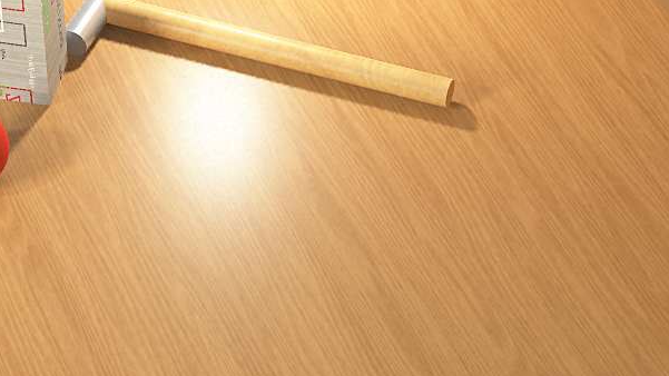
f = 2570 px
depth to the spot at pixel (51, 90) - 2.18 metres
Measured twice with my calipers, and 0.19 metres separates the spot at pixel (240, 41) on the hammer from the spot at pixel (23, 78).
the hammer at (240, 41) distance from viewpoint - 2.21 metres
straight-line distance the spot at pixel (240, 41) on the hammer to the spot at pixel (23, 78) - 0.19 metres
